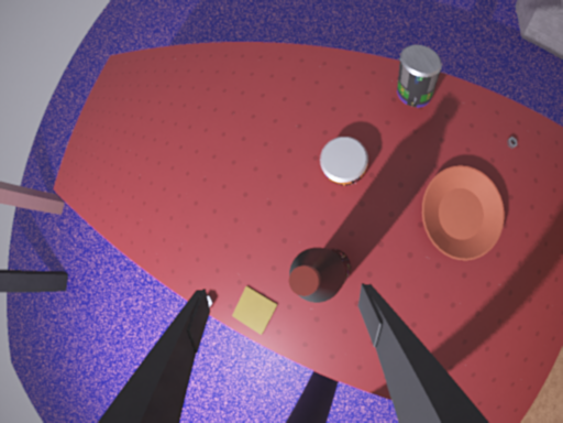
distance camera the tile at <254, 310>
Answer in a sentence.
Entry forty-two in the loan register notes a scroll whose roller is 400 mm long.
The camera sees the tile at <254, 310> at a depth of 484 mm.
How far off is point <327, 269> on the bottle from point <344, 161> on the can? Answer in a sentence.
The segment joining point <344, 161> on the can and point <327, 269> on the bottle has a length of 226 mm.
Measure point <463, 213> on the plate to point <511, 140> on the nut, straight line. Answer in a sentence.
A straight line from point <463, 213> on the plate to point <511, 140> on the nut would be 197 mm long.
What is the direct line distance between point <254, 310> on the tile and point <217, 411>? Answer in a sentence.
The straight-line distance between point <254, 310> on the tile and point <217, 411> is 1158 mm.
